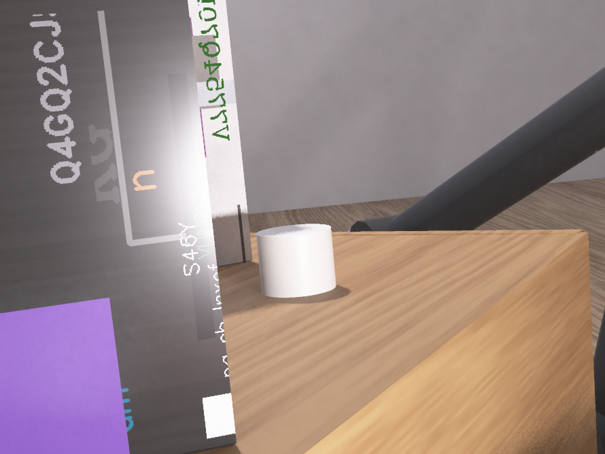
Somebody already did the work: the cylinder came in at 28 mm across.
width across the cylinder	28 mm
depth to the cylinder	369 mm
